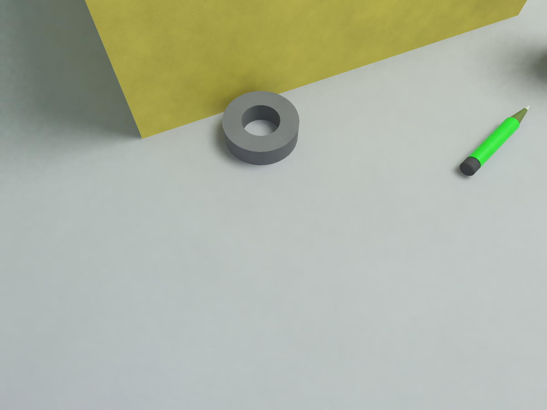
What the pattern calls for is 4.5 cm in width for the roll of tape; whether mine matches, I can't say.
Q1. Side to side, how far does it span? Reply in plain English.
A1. 6.1 cm

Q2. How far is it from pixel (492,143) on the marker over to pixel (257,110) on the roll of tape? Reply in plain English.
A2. 19.5 cm or so.

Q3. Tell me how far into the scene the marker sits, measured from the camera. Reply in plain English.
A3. The depth is 35.3 cm.

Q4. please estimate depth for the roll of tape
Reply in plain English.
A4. Looks like 36.7 cm.

